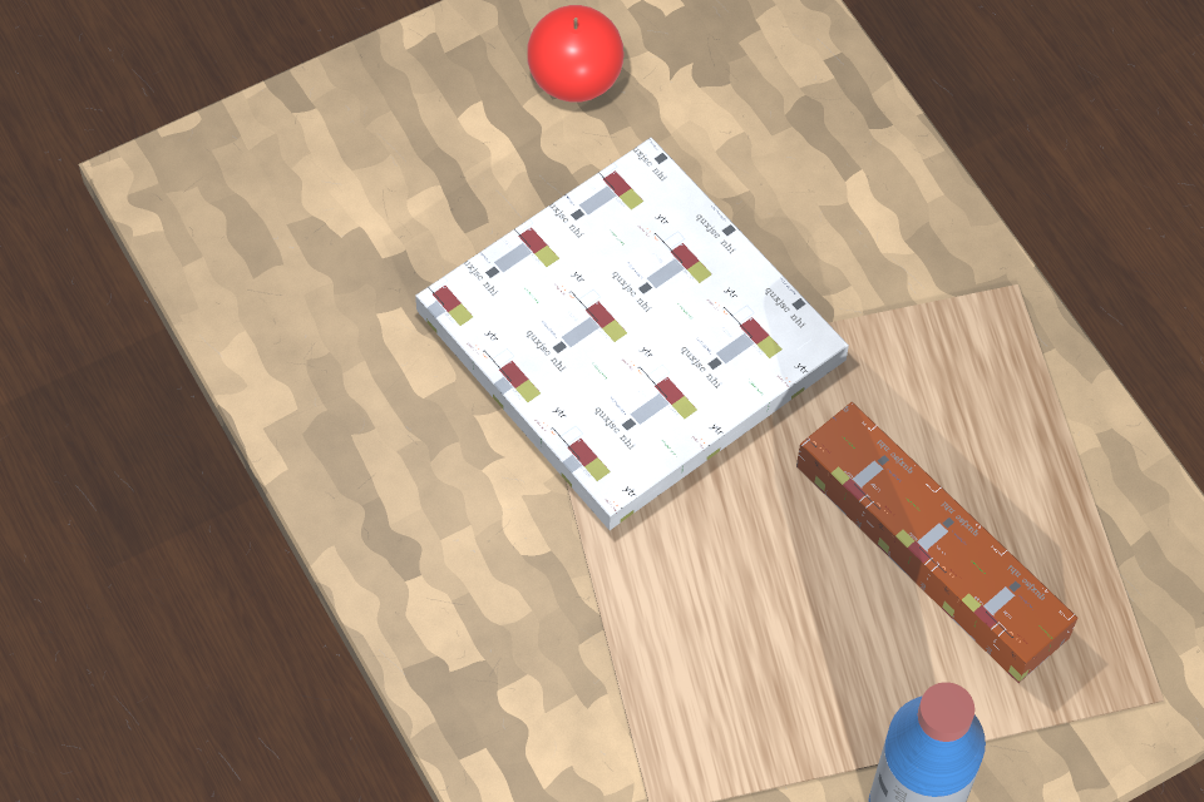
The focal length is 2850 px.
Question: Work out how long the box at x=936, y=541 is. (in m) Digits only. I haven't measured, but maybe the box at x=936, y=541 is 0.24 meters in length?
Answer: 0.2

